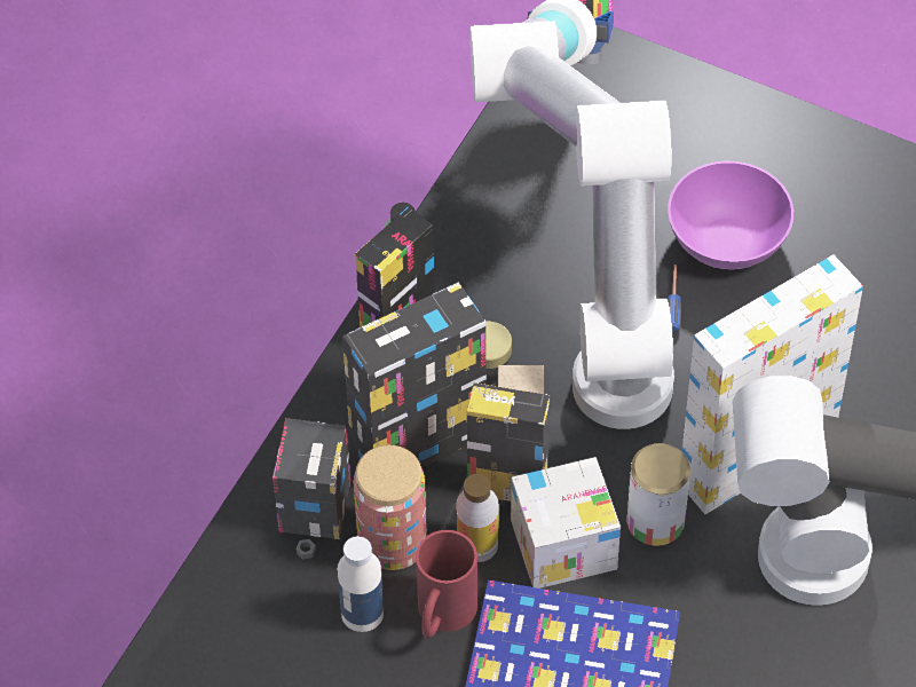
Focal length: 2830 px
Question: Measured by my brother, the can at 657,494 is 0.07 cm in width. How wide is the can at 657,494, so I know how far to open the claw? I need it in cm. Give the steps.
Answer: 0.07 cm can't be right, so I'll go by the picture.
Depth ≈ 315.1 cm
Endpoints: (628, 491), (687, 497)
Apparent size = √((687 − 628)² + (497 − 491)²) = 59 px
Actual size = depth × apparent size / focal length = 315.1 × 59 / 2830 = 6.6 cm
